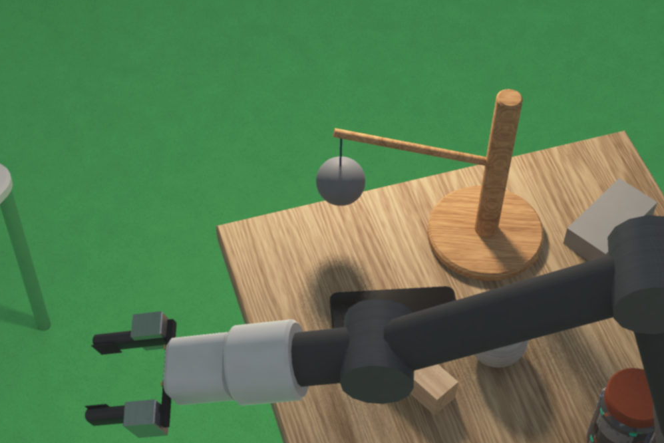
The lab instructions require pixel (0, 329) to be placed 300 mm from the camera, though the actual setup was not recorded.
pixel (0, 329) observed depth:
2544 mm.
